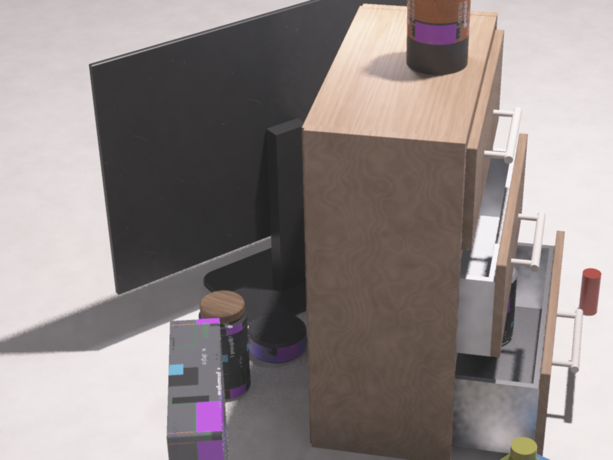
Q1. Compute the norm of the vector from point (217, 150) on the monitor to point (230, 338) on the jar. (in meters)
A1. 0.28 m

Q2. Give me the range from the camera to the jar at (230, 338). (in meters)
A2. 1.75 m

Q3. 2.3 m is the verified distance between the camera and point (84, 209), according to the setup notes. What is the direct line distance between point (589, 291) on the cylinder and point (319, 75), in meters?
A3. 0.52 m

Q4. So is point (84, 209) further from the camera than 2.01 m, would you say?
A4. yes

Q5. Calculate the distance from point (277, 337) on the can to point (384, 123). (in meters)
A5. 0.5 m

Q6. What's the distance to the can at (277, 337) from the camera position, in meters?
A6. 1.91 m

